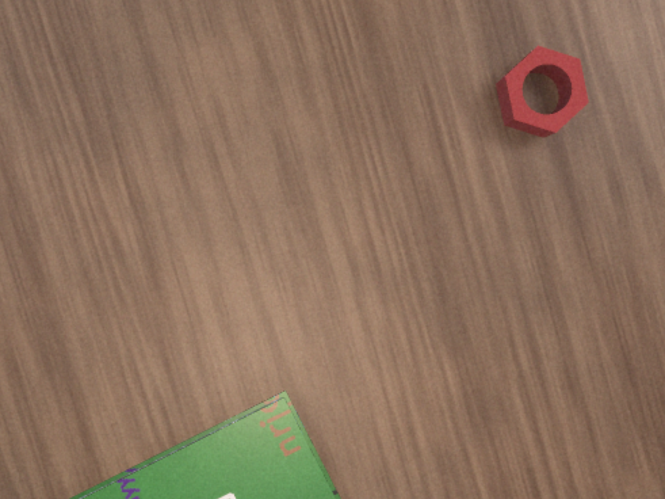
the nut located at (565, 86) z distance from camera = 255 millimeters
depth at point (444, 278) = 263 millimeters
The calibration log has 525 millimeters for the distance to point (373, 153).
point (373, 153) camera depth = 525 millimeters
